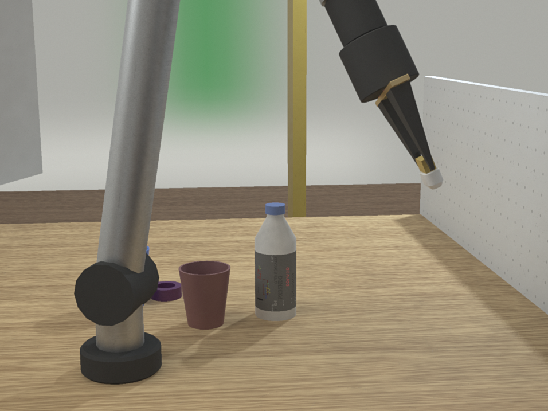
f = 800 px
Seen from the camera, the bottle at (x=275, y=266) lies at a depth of 119.5 centimetres.
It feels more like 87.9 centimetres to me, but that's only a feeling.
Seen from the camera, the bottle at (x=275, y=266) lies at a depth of 119.5 centimetres.
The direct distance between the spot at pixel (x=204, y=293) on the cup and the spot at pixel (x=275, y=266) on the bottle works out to 11.4 centimetres.
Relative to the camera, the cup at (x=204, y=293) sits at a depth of 115.8 centimetres.
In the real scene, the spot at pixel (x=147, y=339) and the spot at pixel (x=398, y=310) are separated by 41.7 centimetres, point to point.
